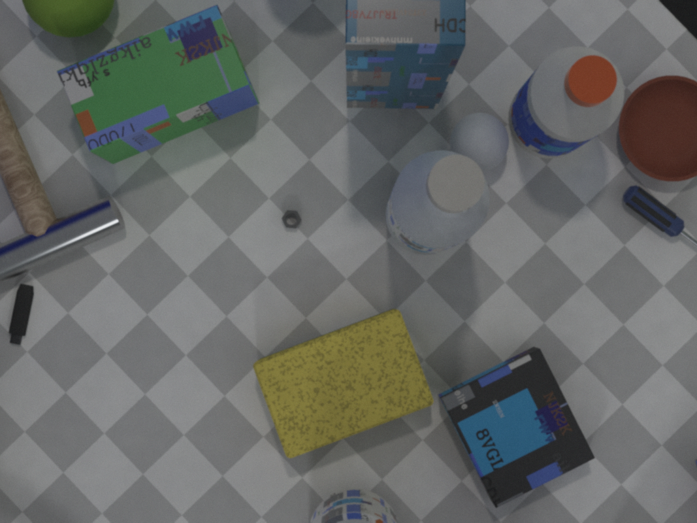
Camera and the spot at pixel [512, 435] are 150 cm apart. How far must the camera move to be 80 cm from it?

70 cm

